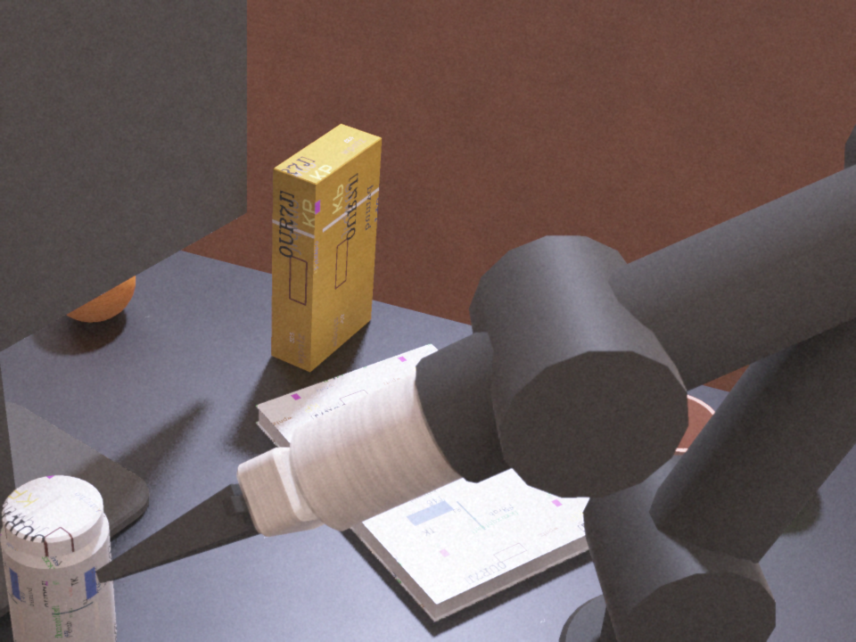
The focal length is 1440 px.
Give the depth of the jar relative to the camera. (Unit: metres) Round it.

0.82 meters

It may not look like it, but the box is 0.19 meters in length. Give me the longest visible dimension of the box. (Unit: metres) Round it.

0.19 meters

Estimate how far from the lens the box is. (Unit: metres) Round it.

1.11 meters

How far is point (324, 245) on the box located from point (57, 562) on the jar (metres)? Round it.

0.36 meters

